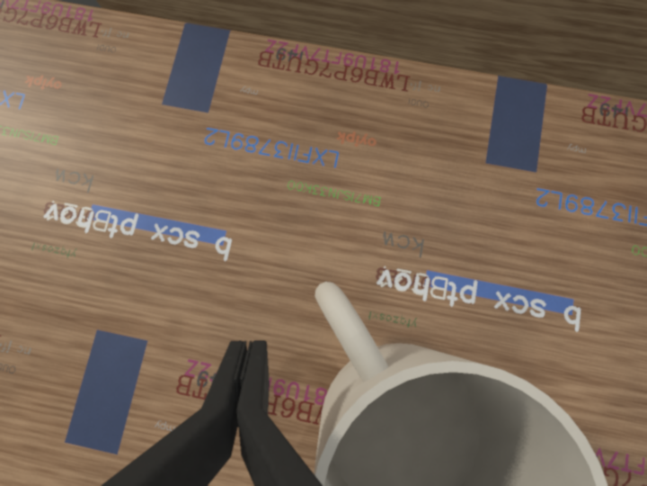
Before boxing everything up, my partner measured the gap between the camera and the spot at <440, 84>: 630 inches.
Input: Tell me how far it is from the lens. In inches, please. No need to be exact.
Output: 630 inches can't be right. It looks like about 10 inches.
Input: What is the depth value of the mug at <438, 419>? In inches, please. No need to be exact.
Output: The depth is 8 inches.
